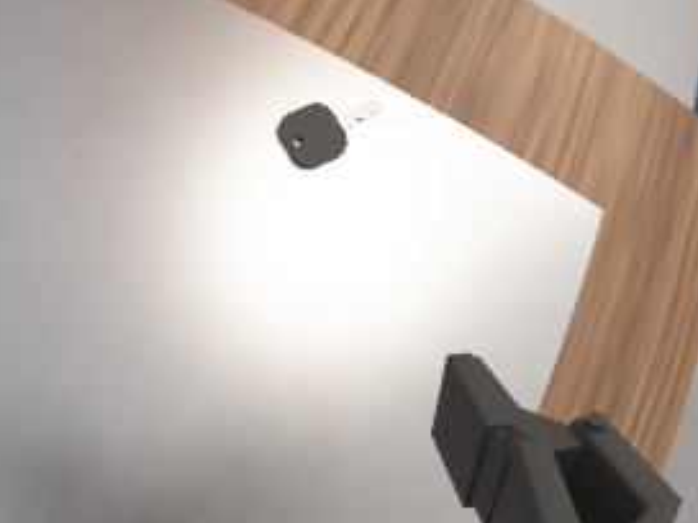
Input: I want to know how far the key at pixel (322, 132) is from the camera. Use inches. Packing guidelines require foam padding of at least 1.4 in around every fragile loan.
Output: The key at pixel (322, 132) has a depth from the camera of 11 in.
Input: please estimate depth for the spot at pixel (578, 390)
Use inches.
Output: The z-distance from the camera to the spot at pixel (578, 390) is 11.3 in.
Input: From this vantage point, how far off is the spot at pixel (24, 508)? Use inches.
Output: The camera depth at the spot at pixel (24, 508) is 8.6 in.
